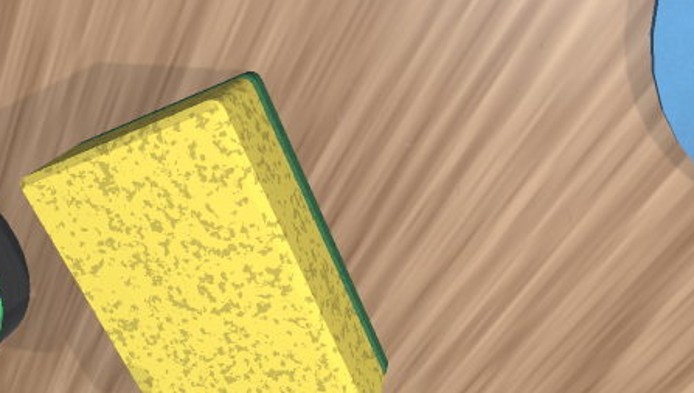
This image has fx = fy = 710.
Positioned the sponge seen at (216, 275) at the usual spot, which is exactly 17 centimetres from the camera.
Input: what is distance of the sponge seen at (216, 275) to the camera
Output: 17 centimetres
